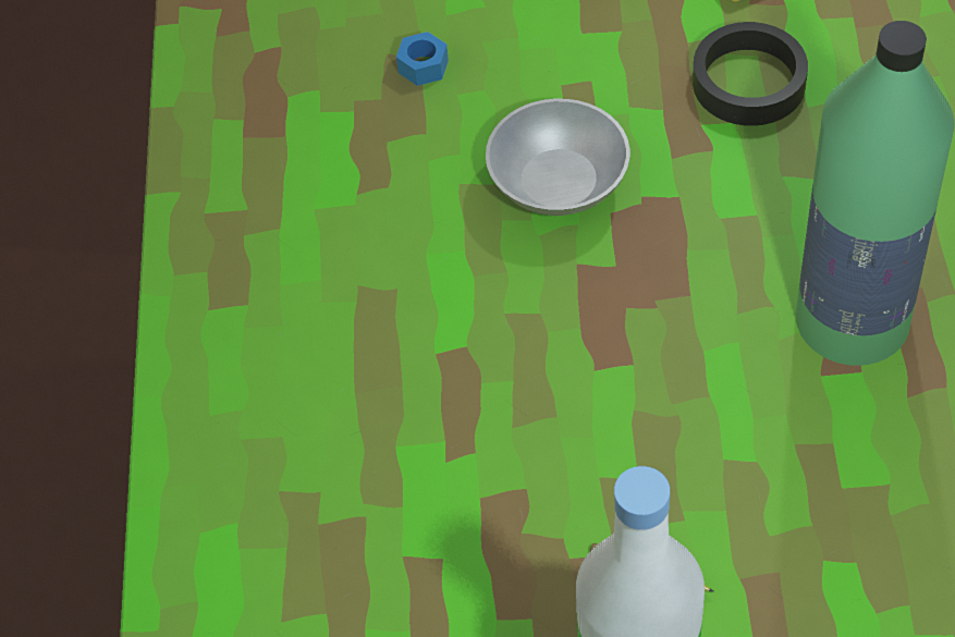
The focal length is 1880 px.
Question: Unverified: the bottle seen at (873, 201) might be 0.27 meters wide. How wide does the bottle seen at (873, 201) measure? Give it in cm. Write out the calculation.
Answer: Distance ~ 128.4 cm
Edge pixels: (814, 179), (936, 206)
Span in pixels = sqrt((936 - 814)**2 + (206 - 179)**2) = 125 px
Real span = distance * span in pixels / focal length = 128.4 * 125 / 1880 = 8.5 cm
